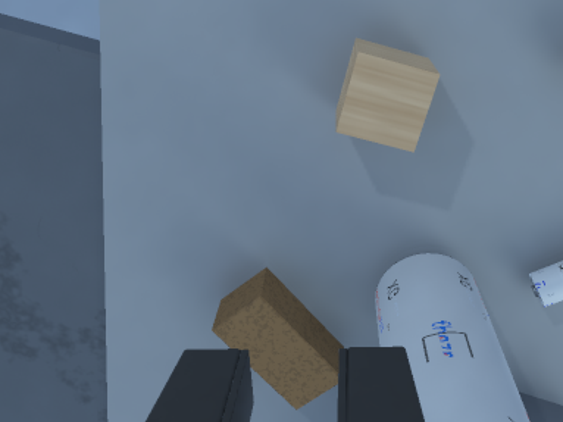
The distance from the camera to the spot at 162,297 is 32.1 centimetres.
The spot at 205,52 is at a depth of 26.7 centimetres.
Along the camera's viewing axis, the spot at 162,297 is 32.1 centimetres out.
